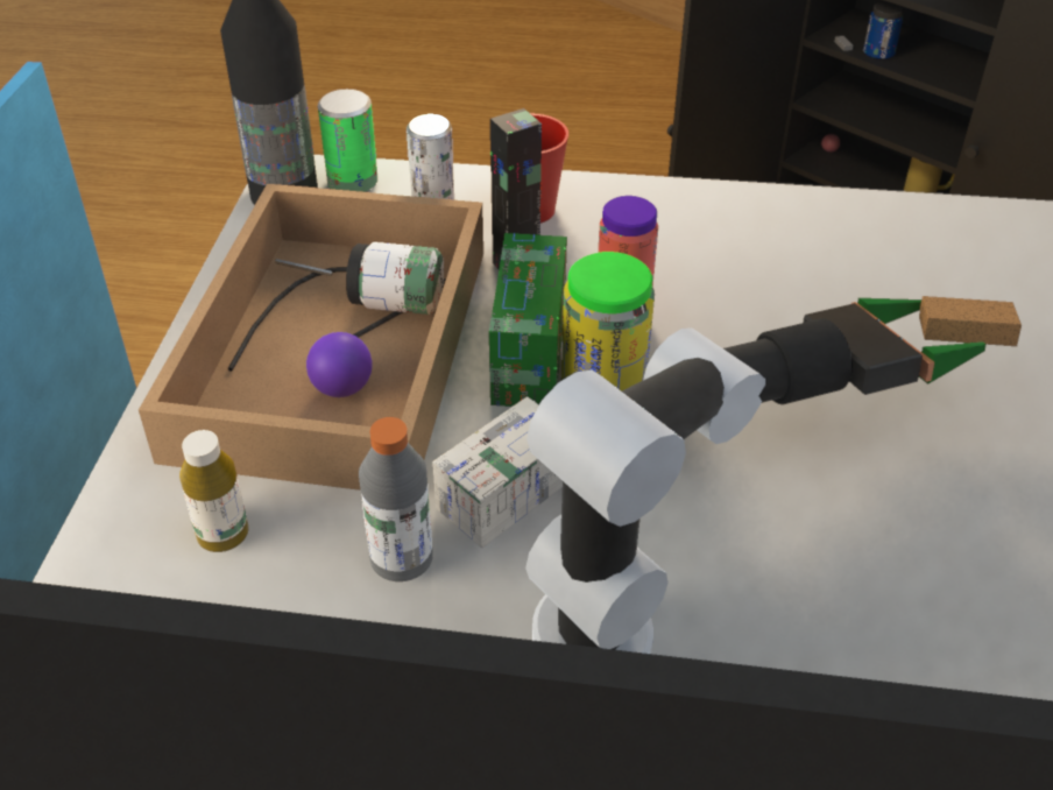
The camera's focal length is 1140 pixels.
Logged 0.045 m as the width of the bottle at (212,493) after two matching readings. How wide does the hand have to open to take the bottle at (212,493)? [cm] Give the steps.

Real span: about 4.5 cm (as stated)
No estimate is needed, so the answer is 4.5 cm.
